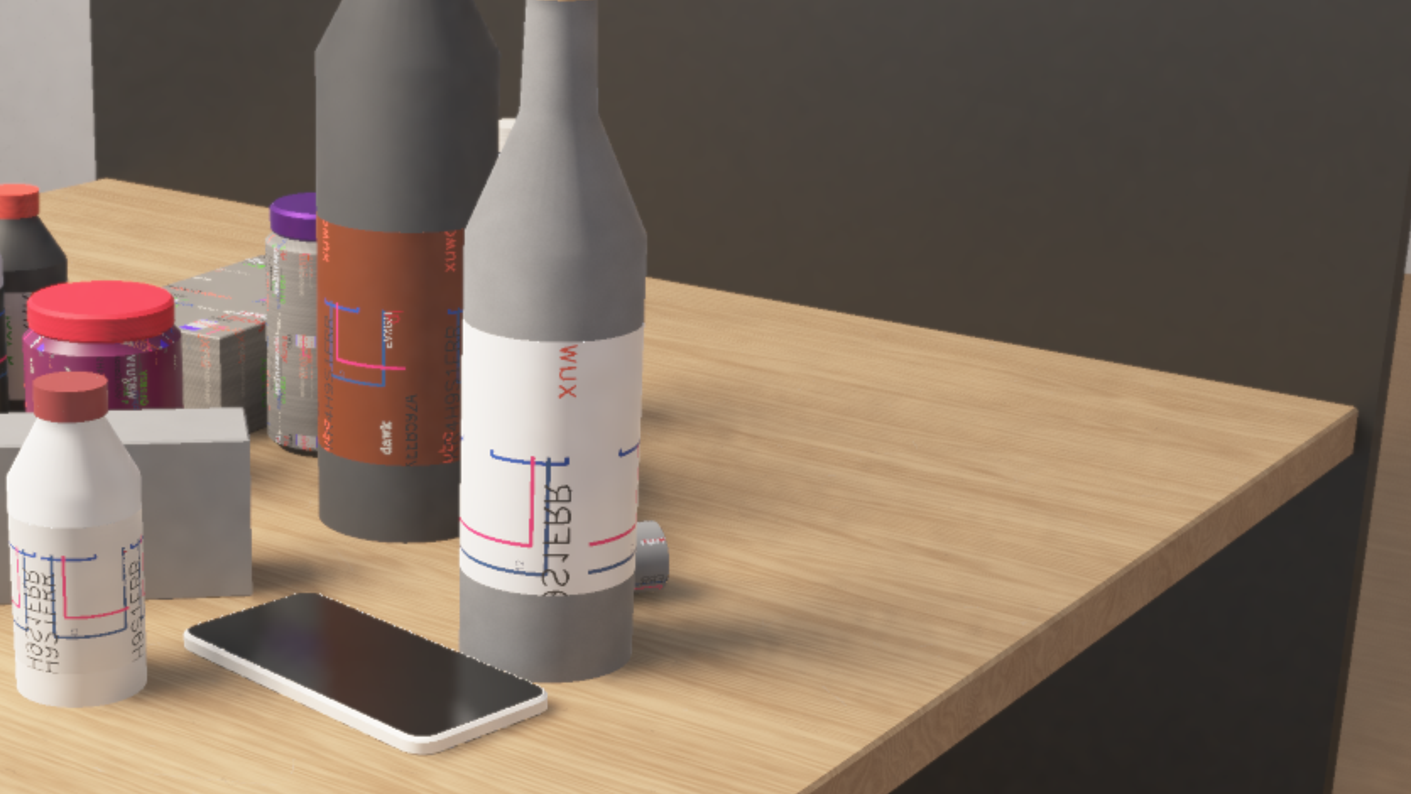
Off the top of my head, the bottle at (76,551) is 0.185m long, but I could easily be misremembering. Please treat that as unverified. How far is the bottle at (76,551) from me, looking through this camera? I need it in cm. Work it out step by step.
Real size ≈ 13.8 cm
Opposite edges: (69, 372), (82, 706)
Size in the image = √((82 − 69)² + (706 − 372)²) = 334 px
Focal length ≈ 2530 px
Depth = focal length × real size ÷ size in the image = 2530 × 13.8 ÷ 334 = 104.5 cm
